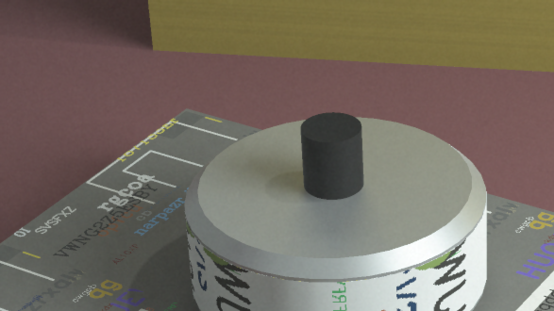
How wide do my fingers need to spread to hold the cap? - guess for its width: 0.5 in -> About 0.6 in.
